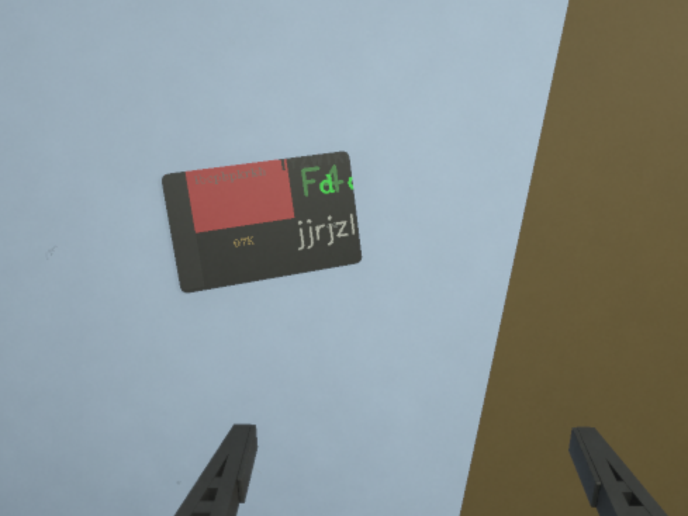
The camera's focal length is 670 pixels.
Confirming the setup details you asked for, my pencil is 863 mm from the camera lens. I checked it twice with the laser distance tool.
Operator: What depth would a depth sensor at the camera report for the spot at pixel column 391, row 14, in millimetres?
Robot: 315 mm
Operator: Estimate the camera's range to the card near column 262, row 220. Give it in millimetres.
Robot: 311 mm
